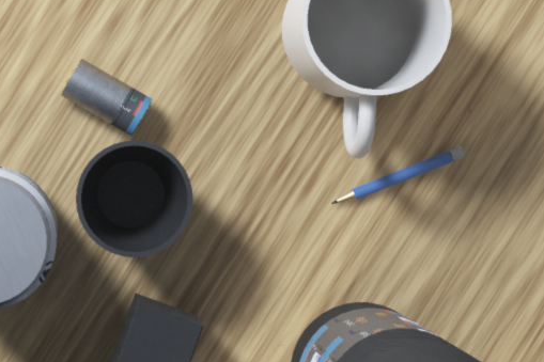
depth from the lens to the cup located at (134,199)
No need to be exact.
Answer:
119 centimetres
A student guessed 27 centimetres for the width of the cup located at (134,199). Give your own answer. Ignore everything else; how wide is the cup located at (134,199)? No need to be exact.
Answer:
7 centimetres
